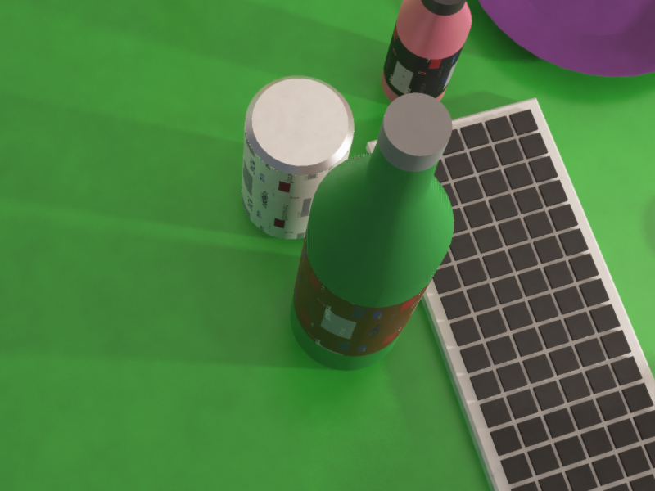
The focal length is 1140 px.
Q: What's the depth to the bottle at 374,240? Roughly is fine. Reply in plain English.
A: Its depth is about 0.56 m.
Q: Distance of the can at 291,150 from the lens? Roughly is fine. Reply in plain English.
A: Its depth is about 0.68 m.
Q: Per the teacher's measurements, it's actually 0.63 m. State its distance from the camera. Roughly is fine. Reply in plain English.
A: The stated value is 0.63 m.
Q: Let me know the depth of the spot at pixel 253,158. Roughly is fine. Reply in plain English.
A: Depth: 0.64 m.
